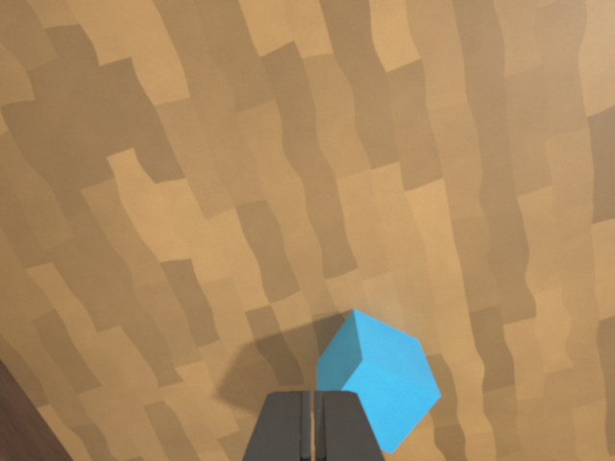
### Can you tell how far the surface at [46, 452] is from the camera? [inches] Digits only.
23.1

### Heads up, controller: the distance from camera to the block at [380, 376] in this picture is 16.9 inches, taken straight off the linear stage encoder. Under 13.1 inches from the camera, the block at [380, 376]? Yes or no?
No

